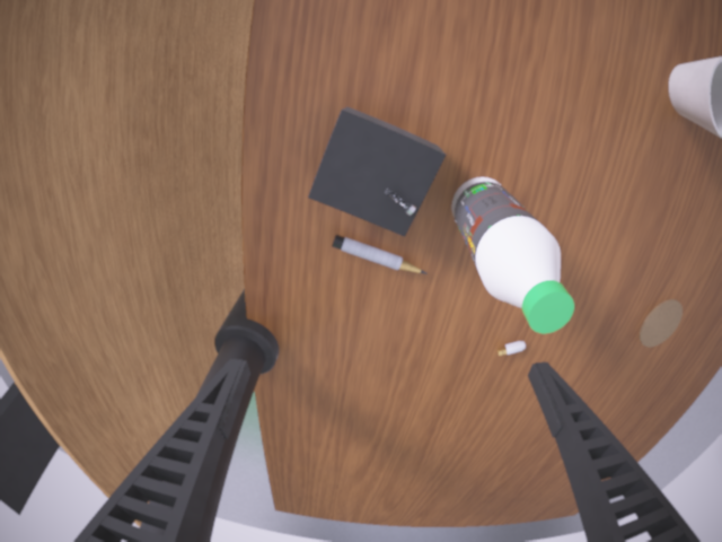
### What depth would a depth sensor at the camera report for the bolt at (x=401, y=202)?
Roughly 287 millimeters.

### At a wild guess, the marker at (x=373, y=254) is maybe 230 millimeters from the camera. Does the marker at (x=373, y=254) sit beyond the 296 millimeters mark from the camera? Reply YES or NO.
YES

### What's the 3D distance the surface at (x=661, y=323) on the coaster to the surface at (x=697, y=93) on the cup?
350 millimeters or so.

